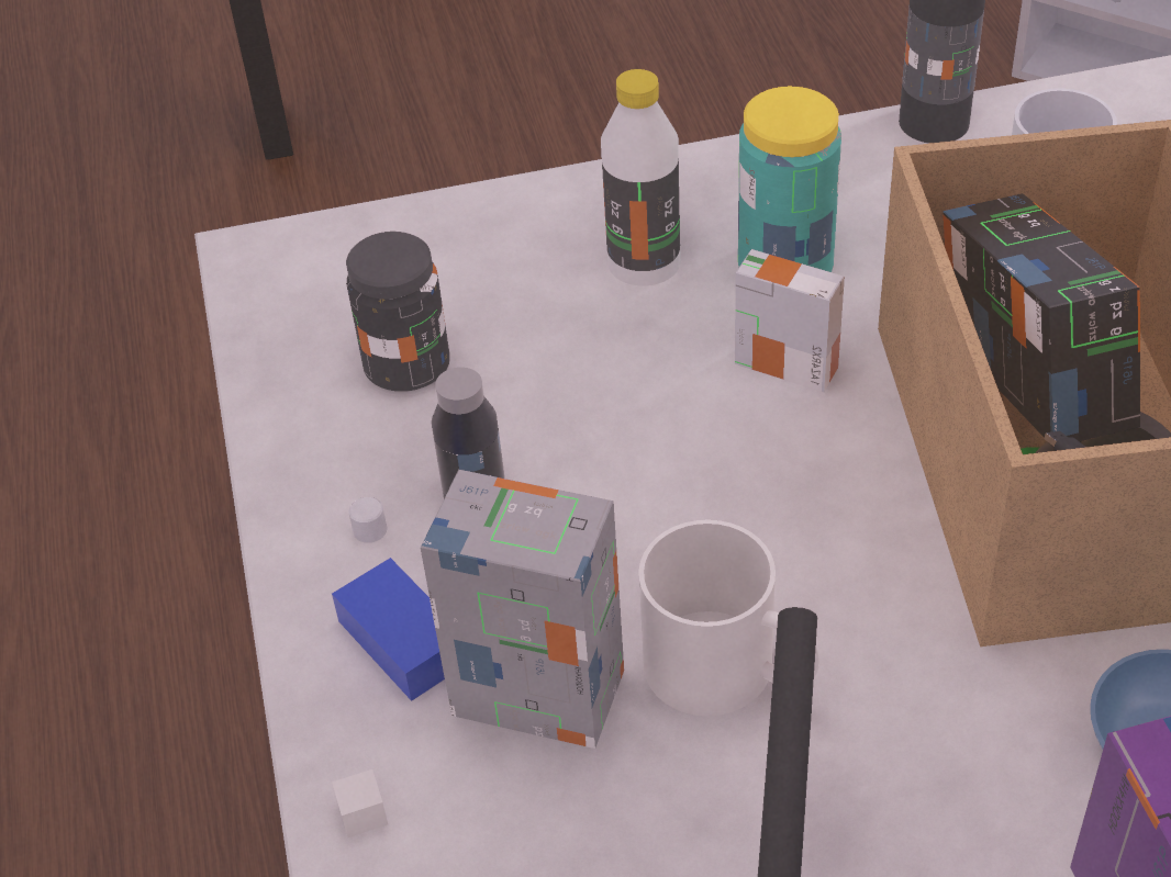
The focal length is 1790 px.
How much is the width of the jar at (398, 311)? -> Around 6.1 centimetres.
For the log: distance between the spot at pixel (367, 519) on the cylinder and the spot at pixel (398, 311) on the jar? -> Around 15.1 centimetres.
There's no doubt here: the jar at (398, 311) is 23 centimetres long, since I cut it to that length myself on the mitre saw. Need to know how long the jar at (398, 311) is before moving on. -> 23 centimetres.
